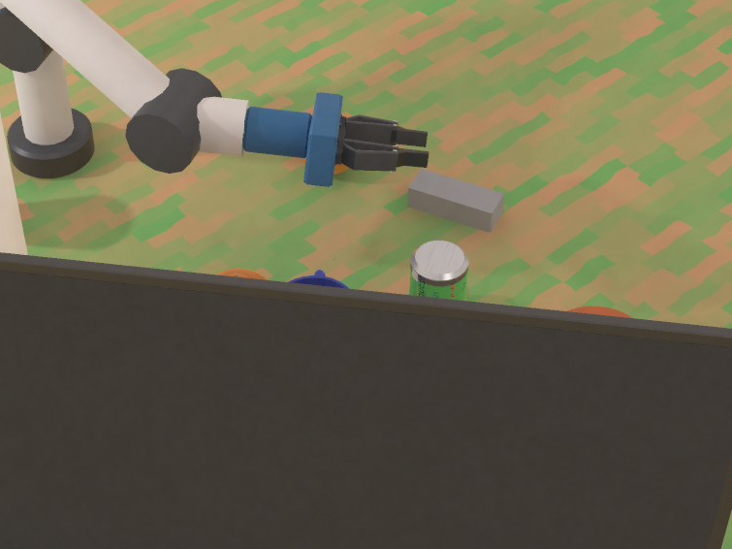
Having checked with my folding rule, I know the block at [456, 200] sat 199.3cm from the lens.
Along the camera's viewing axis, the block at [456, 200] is 199.3cm out.
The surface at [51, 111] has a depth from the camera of 201.9cm.
